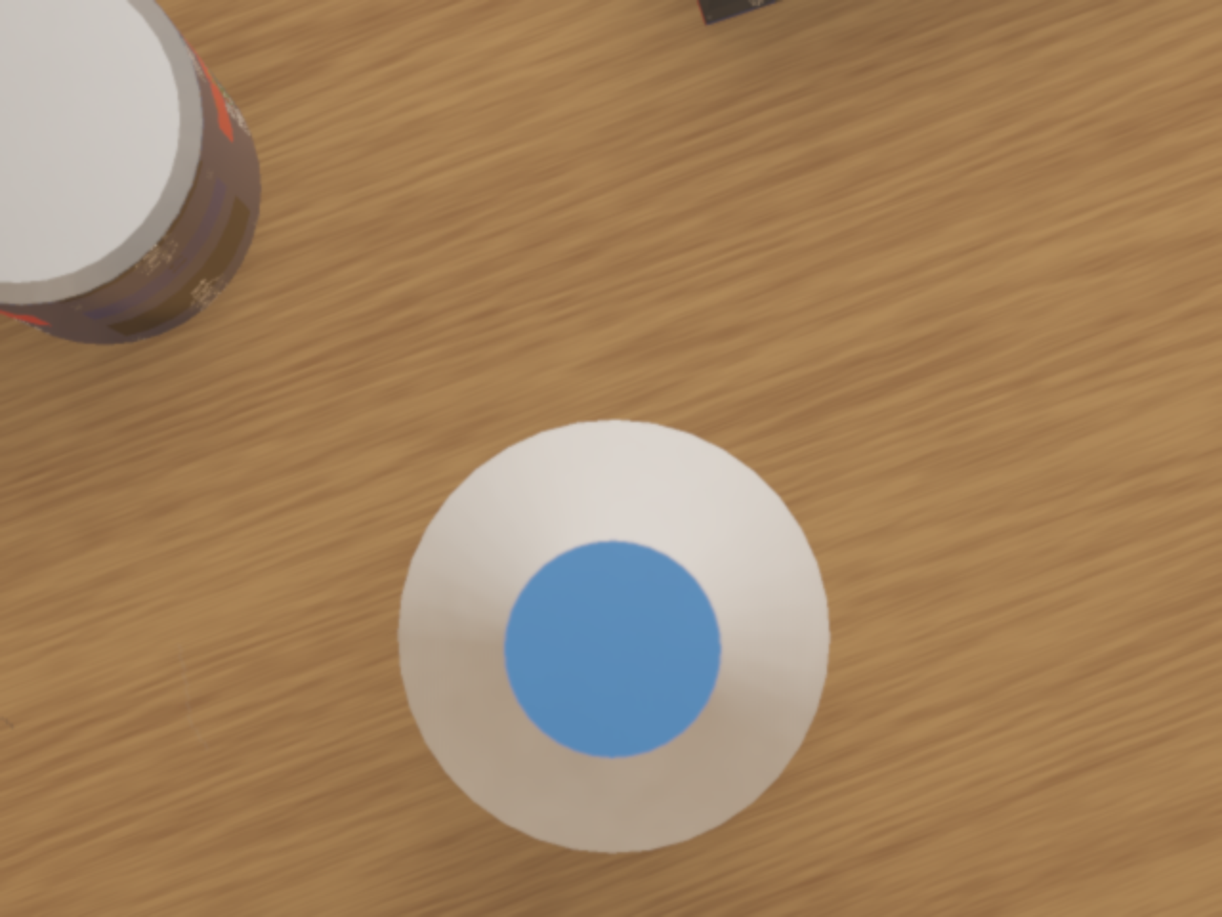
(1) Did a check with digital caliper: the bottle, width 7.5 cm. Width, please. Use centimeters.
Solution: 7.5 cm.
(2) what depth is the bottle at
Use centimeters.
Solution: Approximately 41.5 cm.
